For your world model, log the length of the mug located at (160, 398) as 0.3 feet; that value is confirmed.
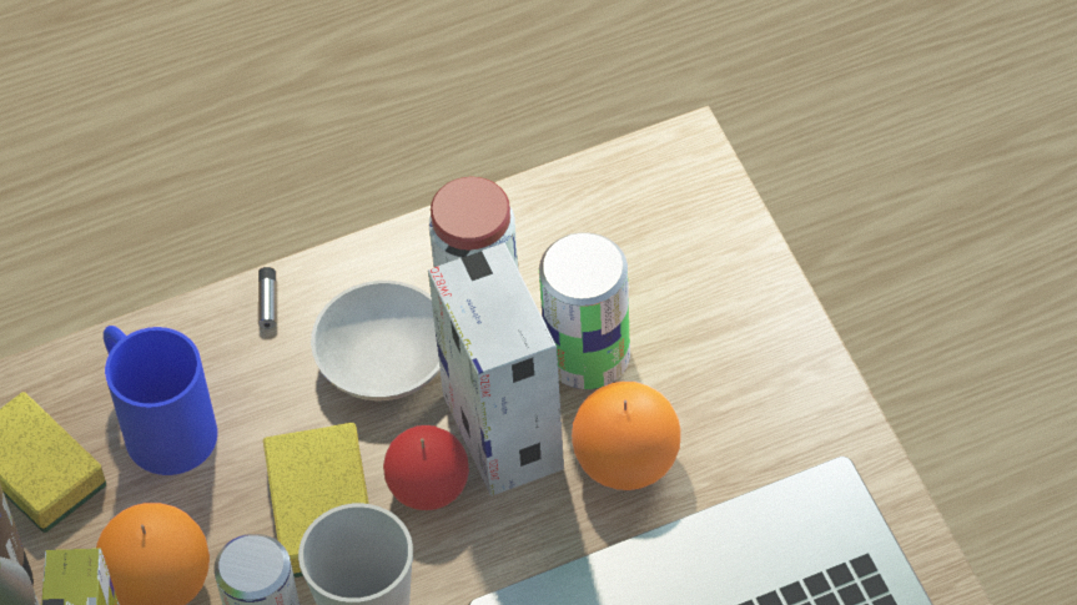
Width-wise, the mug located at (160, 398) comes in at 0.2 feet.
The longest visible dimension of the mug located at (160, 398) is 0.3 feet.
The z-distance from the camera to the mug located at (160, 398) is 6.5 feet.
